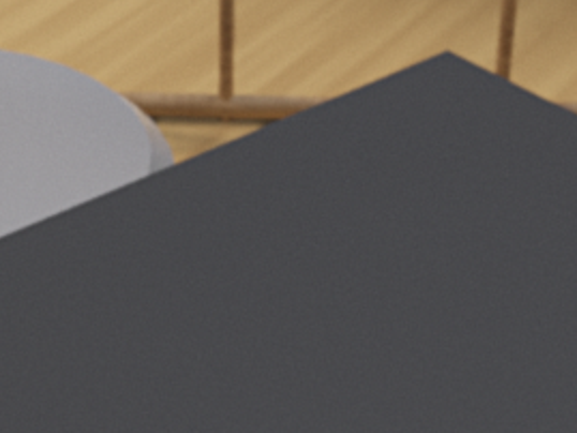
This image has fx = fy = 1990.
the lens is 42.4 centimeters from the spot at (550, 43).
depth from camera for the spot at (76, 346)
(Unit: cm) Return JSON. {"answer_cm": 24.6}
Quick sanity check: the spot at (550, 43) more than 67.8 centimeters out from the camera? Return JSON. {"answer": false}
